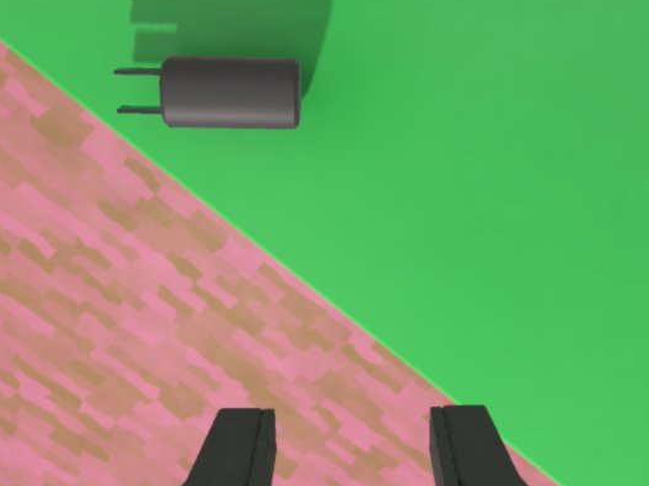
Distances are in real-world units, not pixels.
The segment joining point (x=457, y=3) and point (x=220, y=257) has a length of 766 millimeters.
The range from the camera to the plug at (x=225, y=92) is 260 millimeters.
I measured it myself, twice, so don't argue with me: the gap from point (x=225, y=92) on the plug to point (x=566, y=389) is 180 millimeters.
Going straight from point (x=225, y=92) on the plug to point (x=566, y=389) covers 180 millimeters.
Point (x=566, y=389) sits 323 millimeters from the camera.
